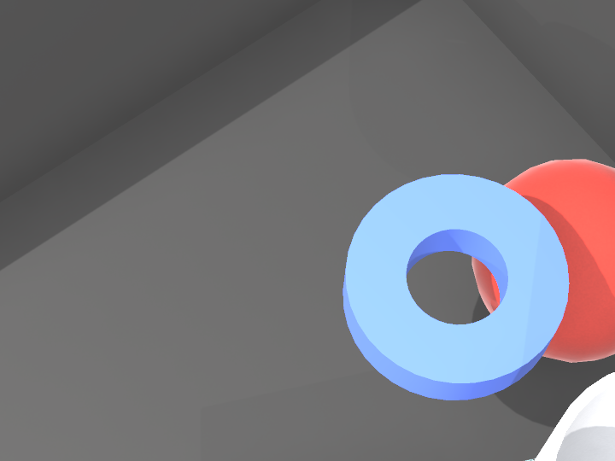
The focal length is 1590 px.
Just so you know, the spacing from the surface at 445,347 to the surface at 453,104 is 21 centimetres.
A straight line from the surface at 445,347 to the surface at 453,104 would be 21 centimetres long.
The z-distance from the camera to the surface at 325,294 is 78 centimetres.
